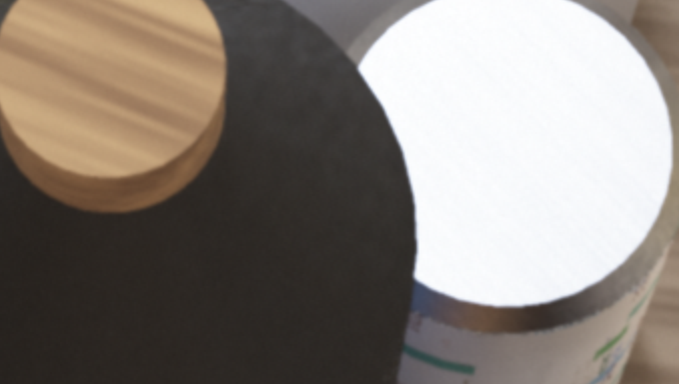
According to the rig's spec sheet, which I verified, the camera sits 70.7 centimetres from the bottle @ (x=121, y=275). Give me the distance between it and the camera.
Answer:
70.7 centimetres
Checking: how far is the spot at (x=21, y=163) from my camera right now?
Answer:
68.7 centimetres
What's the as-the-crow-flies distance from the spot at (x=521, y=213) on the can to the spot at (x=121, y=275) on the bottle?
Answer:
21.6 centimetres
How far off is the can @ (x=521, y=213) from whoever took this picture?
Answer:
91 centimetres
